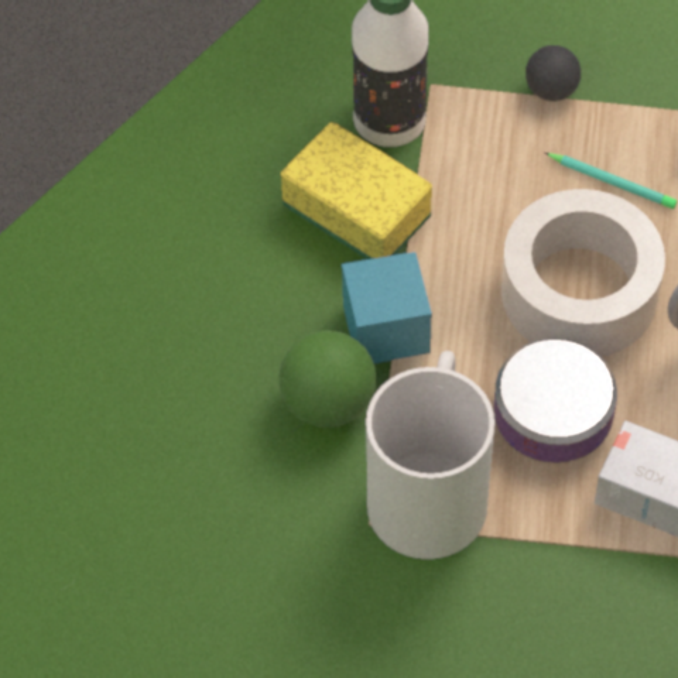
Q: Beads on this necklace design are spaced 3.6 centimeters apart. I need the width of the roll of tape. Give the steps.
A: Depth ≈ 172.7 cm
Opposite edges: (504, 254), (660, 286)
Apparent size = √((660 − 504)² + (286 − 254)²) = 159 px
Focal length ≈ 2440 px
Actual size = depth × apparent size ÷ focal length = 172.7 × 159 ÷ 2440 = 11.3 cm
